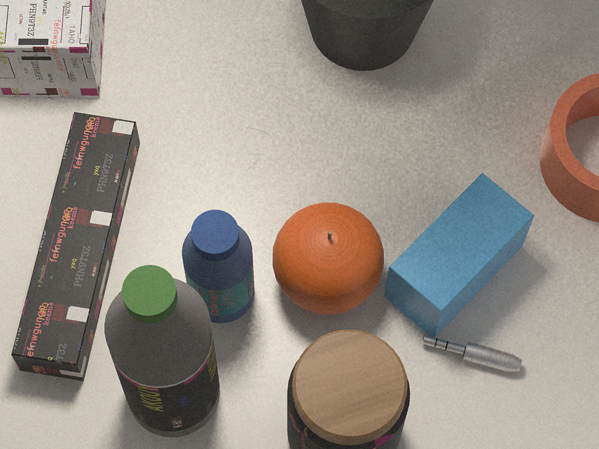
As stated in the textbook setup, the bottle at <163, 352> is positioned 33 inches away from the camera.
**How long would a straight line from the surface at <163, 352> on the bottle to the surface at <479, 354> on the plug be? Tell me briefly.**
10 inches

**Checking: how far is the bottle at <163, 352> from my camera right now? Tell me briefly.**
33 inches, going by the figure you gave.

